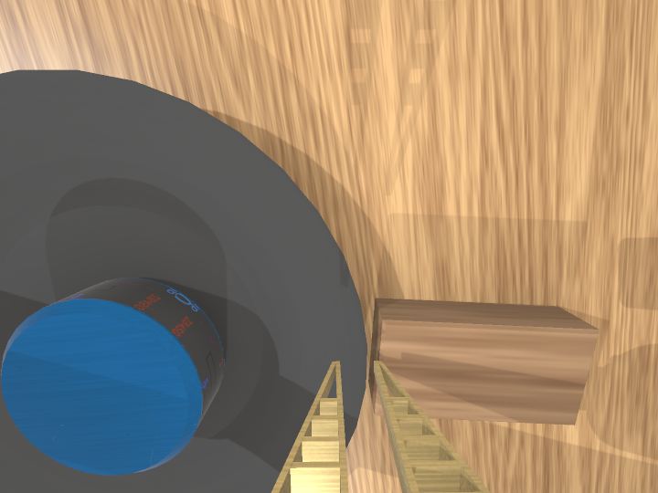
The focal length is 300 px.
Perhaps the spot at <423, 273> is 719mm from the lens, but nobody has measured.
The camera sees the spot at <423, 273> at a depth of 152mm.
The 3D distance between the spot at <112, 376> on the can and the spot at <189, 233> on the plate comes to 66mm.
